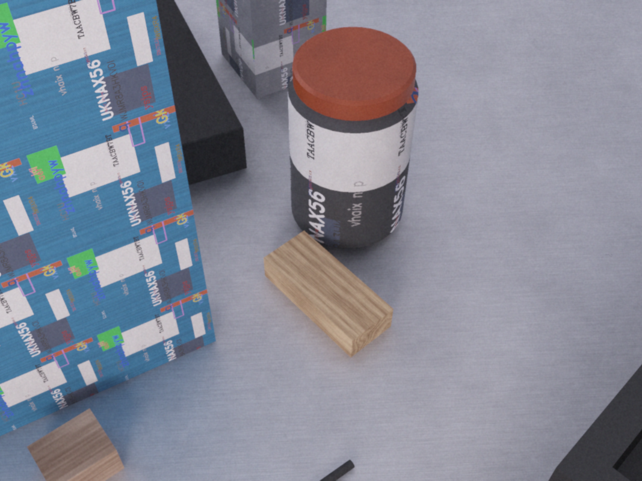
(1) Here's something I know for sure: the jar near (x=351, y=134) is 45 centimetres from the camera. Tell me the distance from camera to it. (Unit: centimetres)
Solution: 45 centimetres
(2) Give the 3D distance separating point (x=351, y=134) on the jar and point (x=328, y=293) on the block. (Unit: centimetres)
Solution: 10.2 centimetres
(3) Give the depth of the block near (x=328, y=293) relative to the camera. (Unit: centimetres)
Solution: 49 centimetres
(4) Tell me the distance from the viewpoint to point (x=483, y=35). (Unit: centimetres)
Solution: 69 centimetres
